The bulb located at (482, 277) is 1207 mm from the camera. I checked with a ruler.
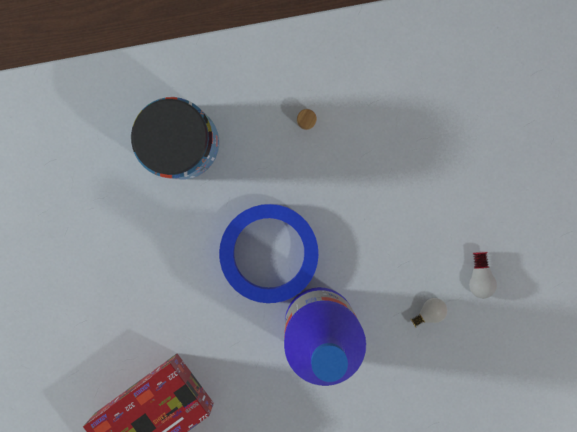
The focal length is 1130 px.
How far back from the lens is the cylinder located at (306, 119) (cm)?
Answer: Around 120.1 centimeters
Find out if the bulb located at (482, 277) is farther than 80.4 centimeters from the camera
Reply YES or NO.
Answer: YES
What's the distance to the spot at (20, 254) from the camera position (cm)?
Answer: Around 123.2 centimeters
